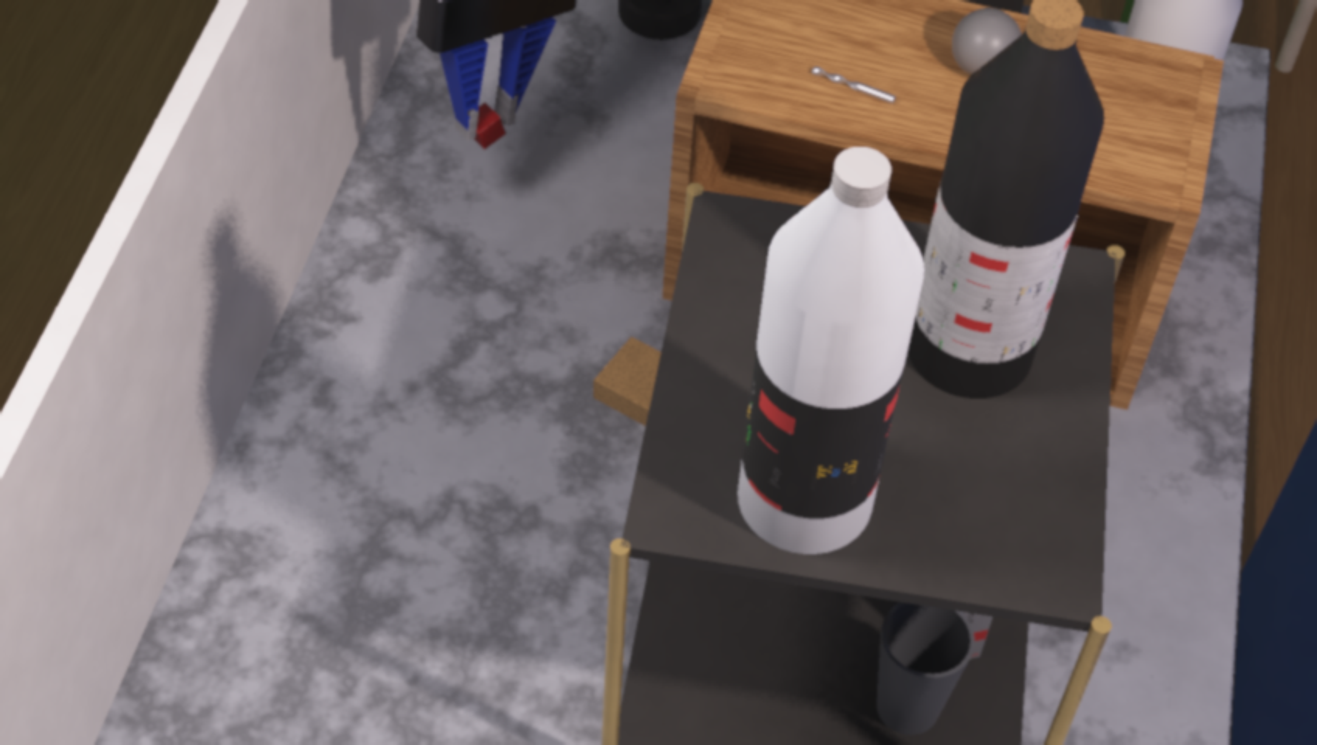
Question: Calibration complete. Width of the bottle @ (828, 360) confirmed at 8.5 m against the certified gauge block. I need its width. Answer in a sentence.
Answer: That 8.5 m doesn't fit this picture. I'd estimate 8.5 cm.

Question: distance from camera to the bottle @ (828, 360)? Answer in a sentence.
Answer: The camera is 117.3 cm from the bottle @ (828, 360).

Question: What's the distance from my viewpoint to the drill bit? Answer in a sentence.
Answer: The camera is 167.4 cm from the drill bit.

